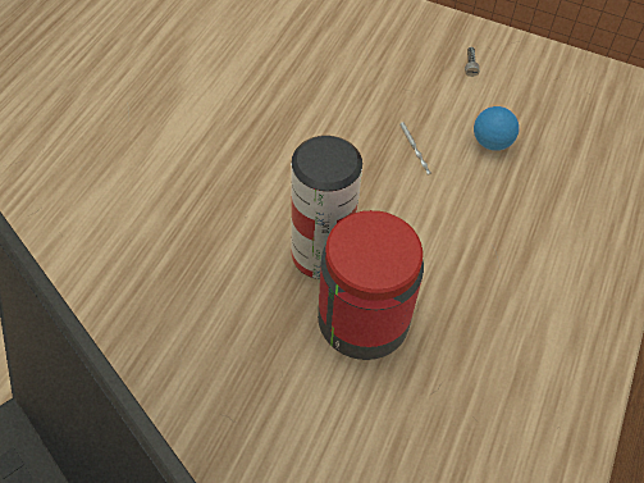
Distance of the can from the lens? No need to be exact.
56 centimeters.
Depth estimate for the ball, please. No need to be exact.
72 centimeters.
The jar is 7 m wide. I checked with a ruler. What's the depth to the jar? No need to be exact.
53 centimeters.
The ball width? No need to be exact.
4 centimeters.
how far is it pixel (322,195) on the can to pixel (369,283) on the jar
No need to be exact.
7 centimeters.
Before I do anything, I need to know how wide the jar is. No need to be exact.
I think there's been a mix-up: it looks like 7 centimeters, not 7 m.
